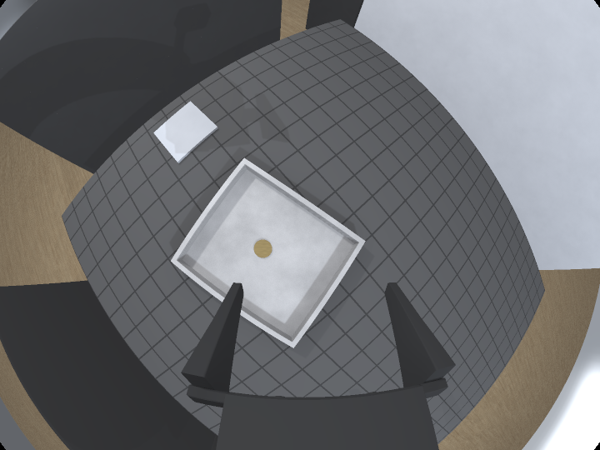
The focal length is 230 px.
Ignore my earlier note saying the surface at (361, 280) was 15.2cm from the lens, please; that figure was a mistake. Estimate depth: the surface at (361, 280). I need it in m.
0.29
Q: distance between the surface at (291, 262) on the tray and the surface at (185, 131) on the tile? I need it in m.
0.242
